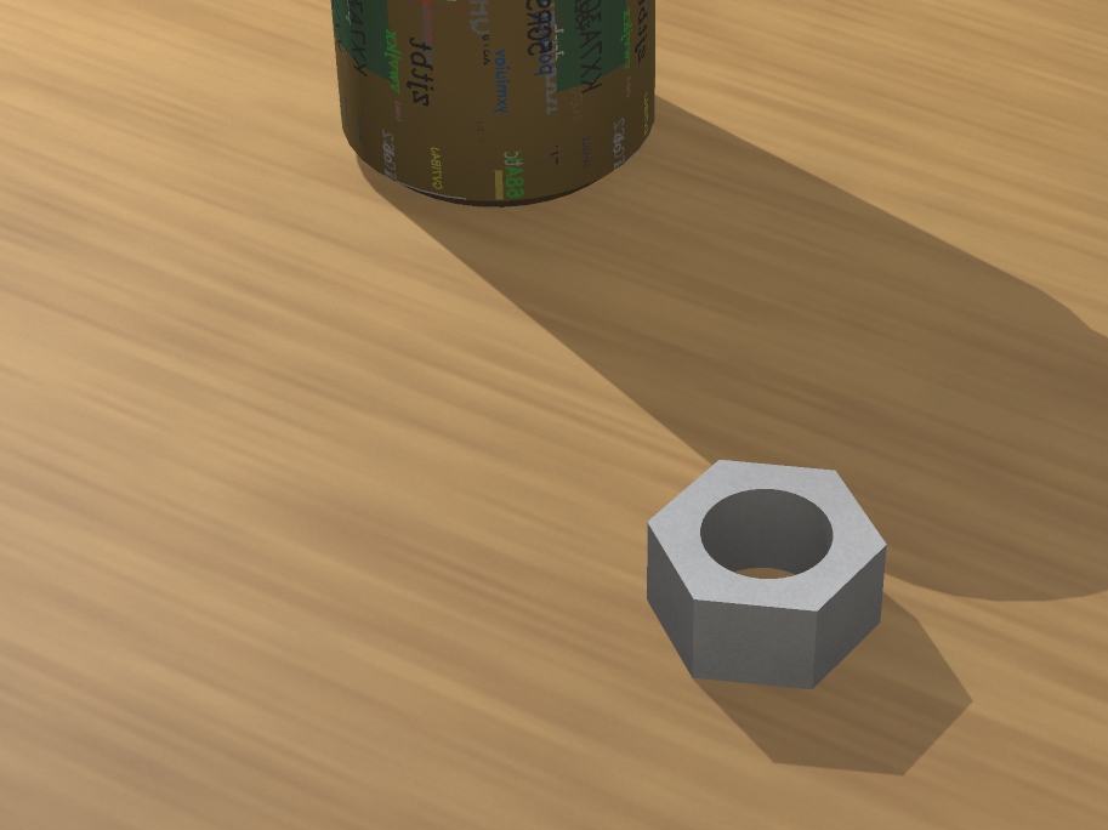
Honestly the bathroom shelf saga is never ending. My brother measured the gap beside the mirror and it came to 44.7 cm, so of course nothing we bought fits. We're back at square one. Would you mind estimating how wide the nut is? Around 4.4 cm
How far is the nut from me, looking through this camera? Around 51 cm
